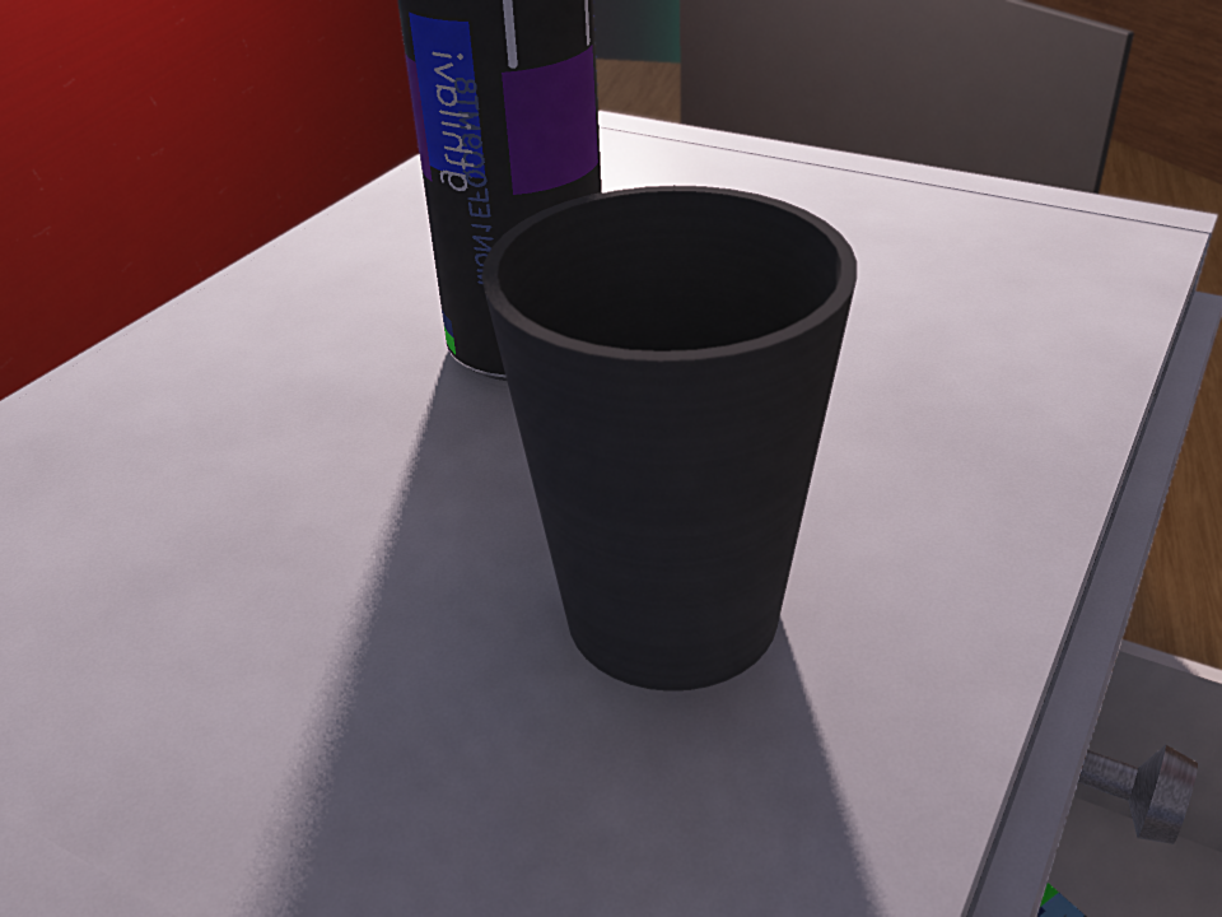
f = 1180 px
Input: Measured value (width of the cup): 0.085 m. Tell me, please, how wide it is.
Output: 0.085 m.
